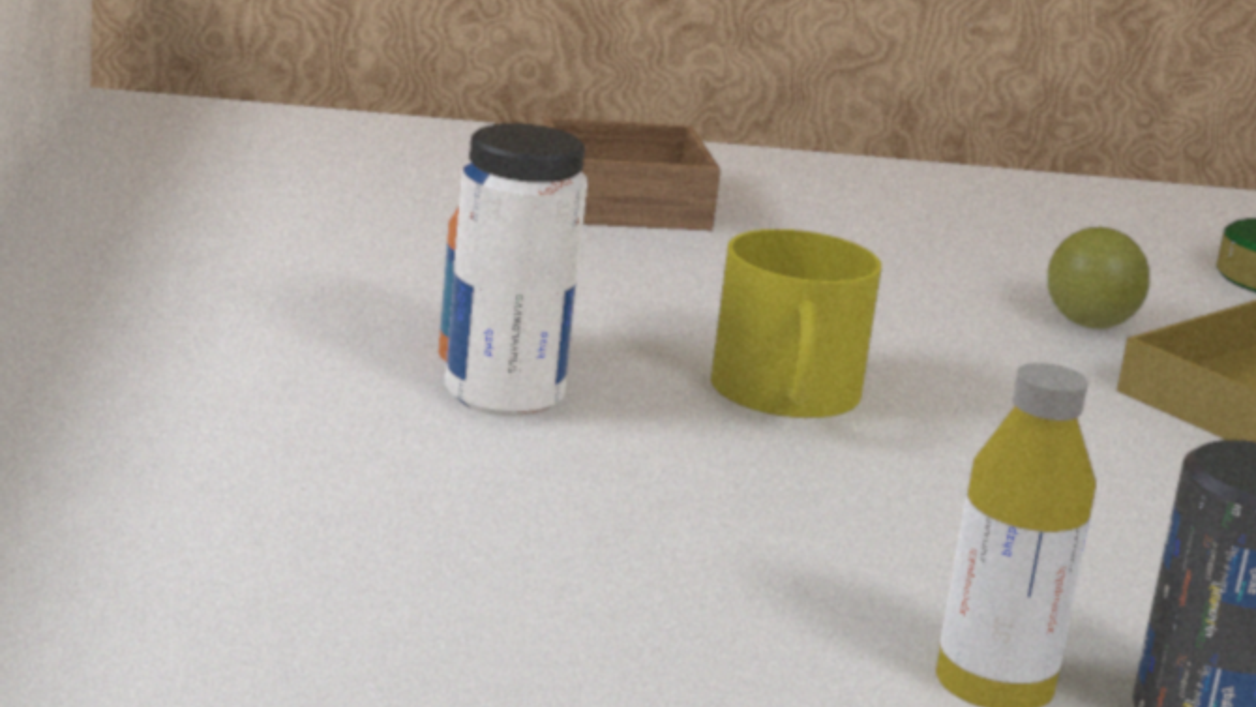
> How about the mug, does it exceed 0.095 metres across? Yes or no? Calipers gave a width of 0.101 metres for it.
Yes.
